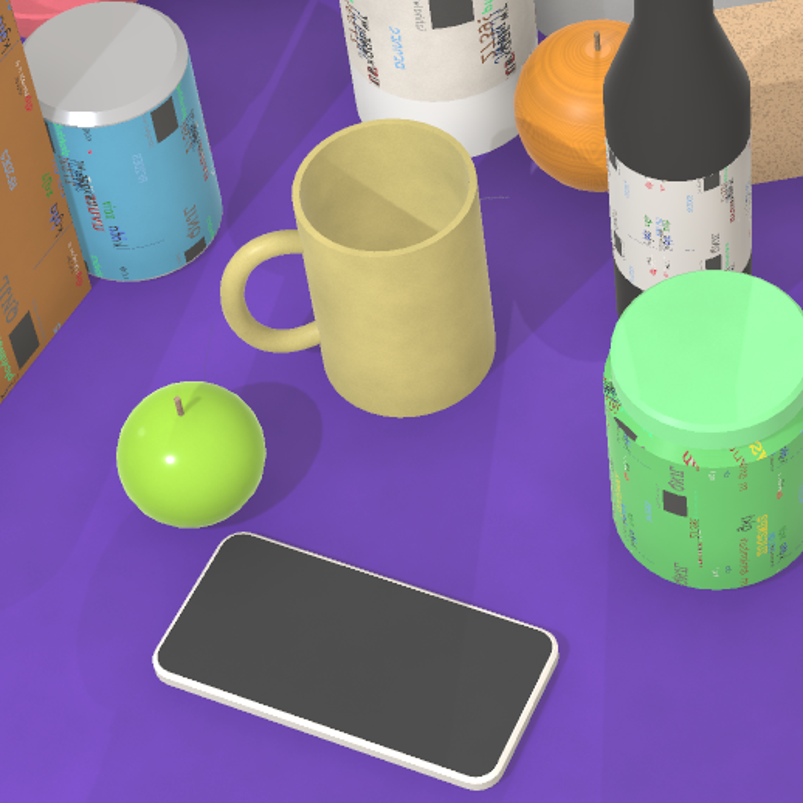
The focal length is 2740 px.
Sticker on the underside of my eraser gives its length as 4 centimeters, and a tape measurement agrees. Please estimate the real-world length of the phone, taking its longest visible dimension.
15 centimeters

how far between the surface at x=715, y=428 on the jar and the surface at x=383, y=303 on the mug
16.4 centimeters

